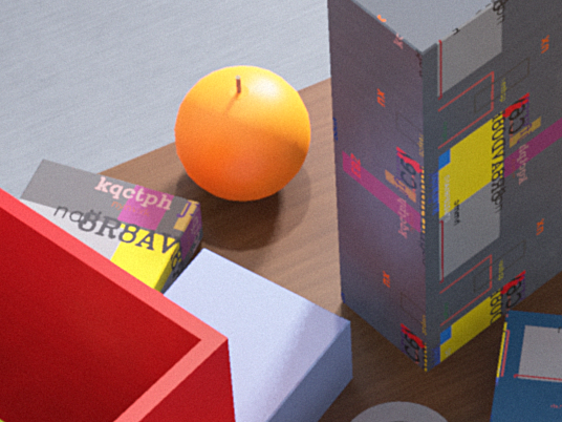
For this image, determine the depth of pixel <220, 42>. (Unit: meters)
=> 2.7
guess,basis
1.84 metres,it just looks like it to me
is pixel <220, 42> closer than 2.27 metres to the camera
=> No.
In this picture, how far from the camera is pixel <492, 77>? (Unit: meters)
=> 1.4
